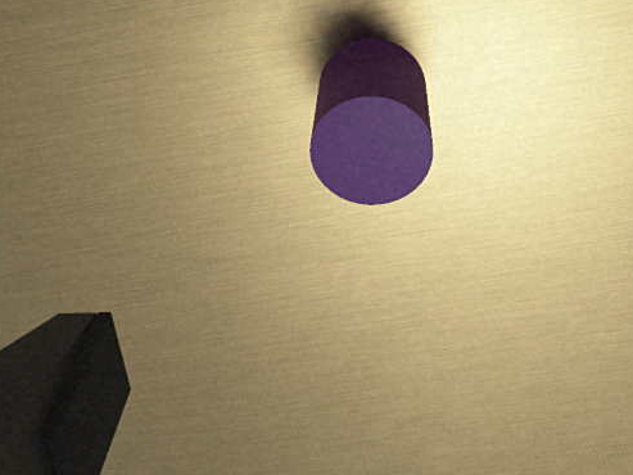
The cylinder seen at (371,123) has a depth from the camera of 177 mm.
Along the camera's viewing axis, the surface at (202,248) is 243 mm out.
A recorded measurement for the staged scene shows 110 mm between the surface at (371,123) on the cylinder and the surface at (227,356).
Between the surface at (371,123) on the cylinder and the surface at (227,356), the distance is 110 mm.
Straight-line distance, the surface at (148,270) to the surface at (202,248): 18 mm.
